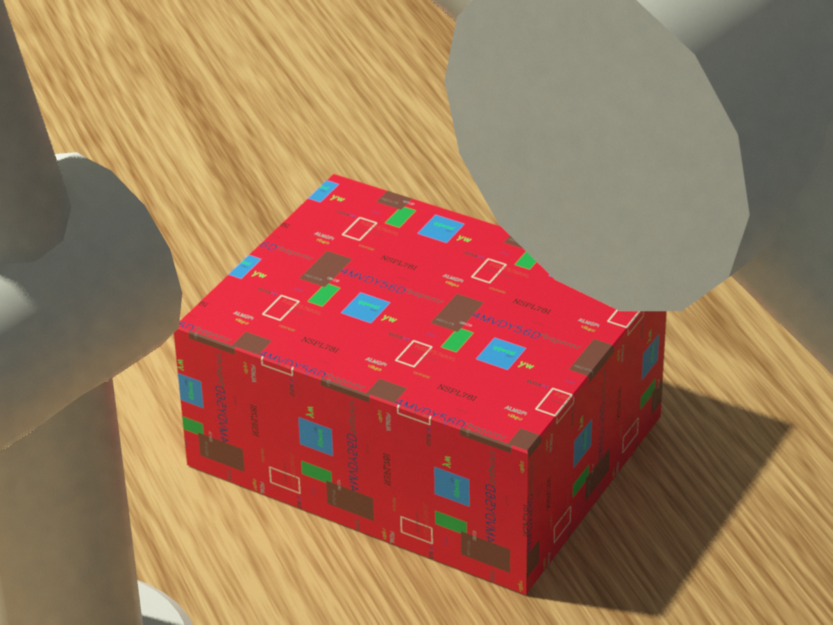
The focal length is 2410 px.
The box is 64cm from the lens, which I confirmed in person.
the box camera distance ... 64cm.
